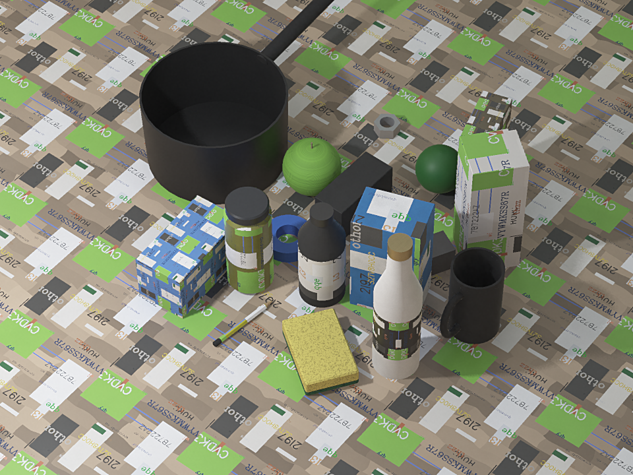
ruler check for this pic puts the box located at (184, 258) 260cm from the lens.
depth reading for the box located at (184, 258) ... 260cm
